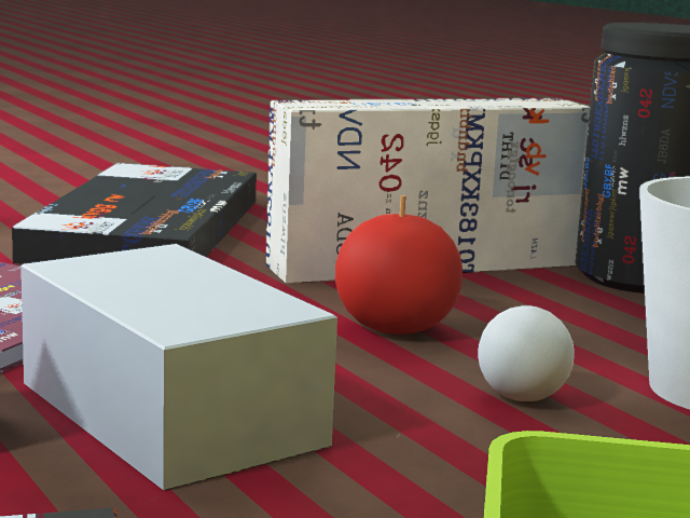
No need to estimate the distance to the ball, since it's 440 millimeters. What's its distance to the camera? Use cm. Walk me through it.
Distance ≈ 44.0 cm (from the question)
No estimate is needed, so the answer is 44.0 cm.
